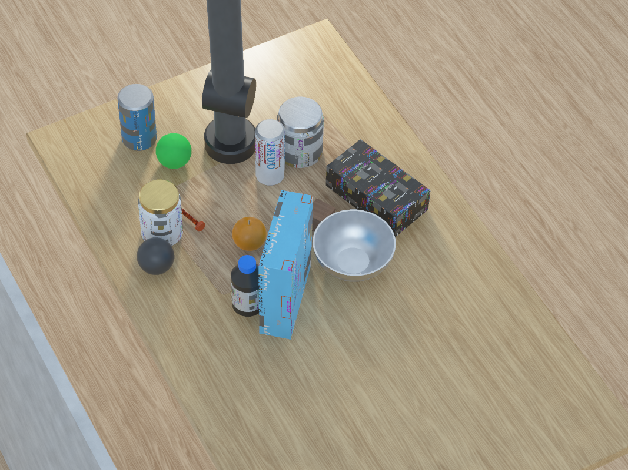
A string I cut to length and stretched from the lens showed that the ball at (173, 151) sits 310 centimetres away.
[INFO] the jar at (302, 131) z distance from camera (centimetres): 307
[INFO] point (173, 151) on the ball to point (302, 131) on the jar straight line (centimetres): 24
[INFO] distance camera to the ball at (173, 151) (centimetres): 310
